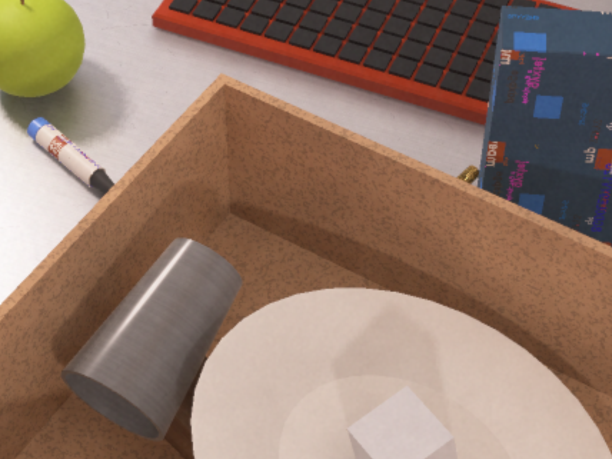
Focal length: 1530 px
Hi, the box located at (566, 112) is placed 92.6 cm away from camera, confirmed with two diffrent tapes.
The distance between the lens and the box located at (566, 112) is 92.6 cm.
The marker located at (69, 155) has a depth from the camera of 107.7 cm.
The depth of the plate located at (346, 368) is 90 cm.
